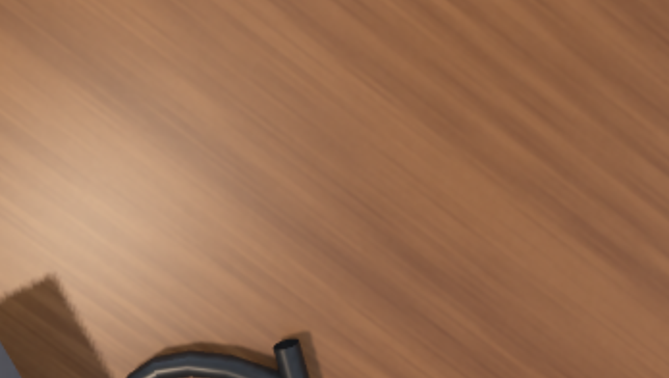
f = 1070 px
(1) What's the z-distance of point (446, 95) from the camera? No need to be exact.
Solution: 10 inches.
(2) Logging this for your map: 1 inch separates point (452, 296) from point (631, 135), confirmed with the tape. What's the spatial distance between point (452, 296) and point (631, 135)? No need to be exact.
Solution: 1 inch.
